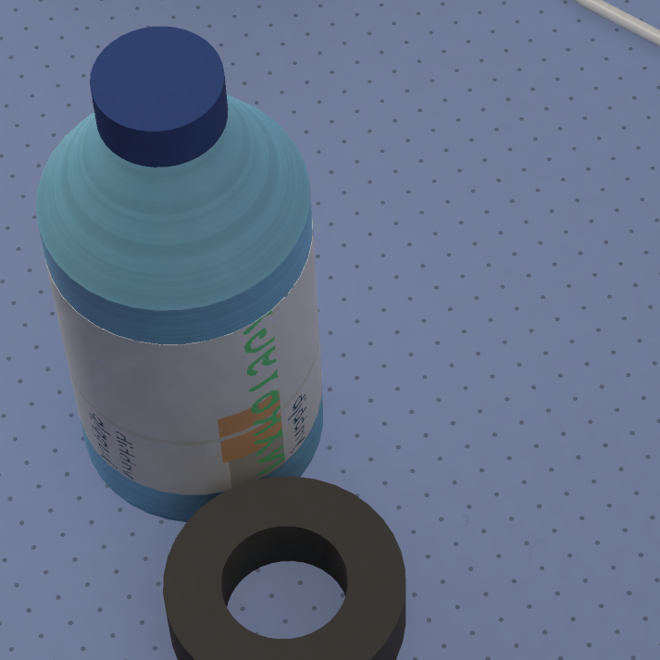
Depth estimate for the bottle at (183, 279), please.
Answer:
22.4 in
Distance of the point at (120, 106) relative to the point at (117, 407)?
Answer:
3.8 in
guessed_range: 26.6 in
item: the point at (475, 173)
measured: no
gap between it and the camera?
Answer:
28.2 in
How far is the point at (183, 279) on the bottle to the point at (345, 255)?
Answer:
5.5 in
